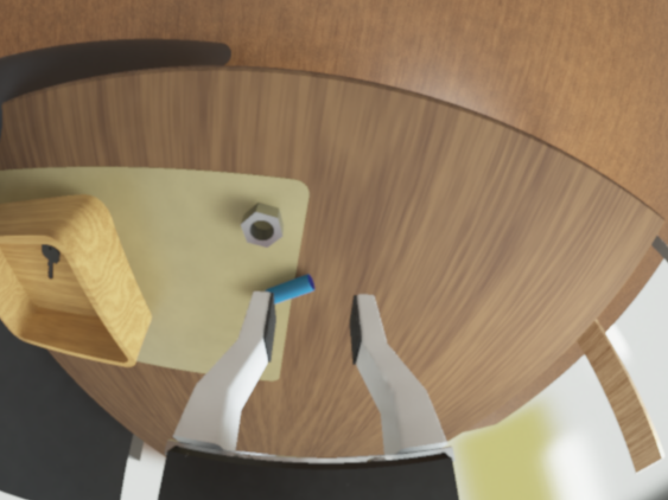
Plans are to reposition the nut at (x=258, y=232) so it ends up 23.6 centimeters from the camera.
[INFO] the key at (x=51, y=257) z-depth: 18.8 centimeters
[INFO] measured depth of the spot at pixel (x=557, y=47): 79 centimeters
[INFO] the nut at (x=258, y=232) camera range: 20 centimeters
